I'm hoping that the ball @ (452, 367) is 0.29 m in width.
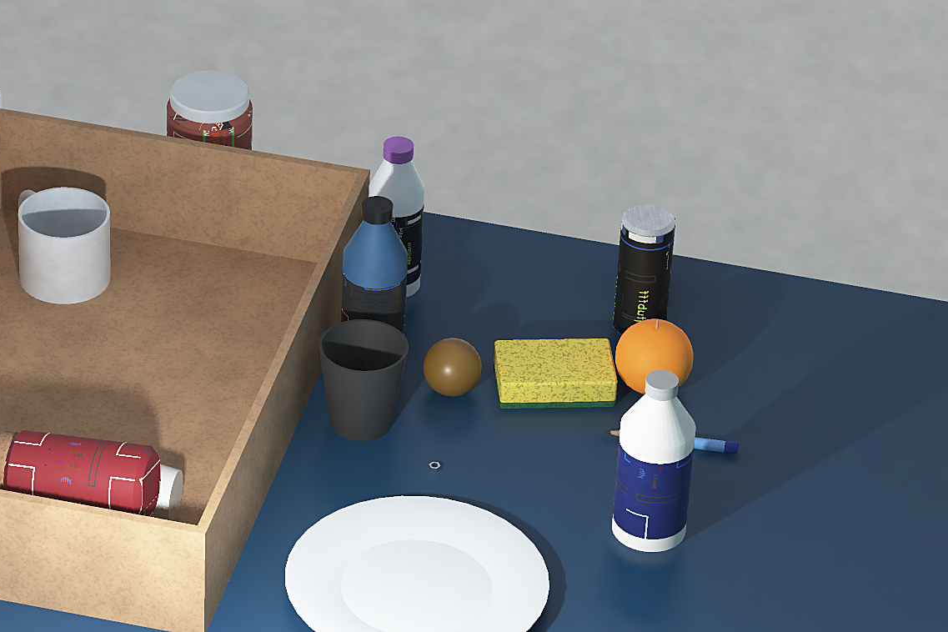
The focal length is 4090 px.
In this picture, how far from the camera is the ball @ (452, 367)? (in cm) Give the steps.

True span ≈ 5.5 cm
Edges: (423, 367), (480, 367)
Span in the image = 480 - 423 = 57 px
Distance from the camera = focal length · true span / span in the image = 4090 · 5.5 / 57 = 394.6 cm
